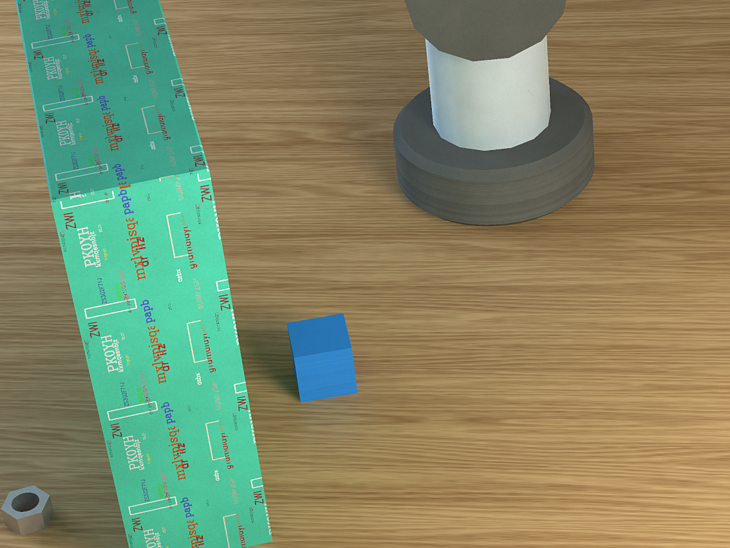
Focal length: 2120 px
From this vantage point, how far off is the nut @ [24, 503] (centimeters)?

94.7

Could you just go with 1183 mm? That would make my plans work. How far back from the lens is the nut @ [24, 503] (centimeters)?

94.7

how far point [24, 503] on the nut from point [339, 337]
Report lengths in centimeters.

16.3

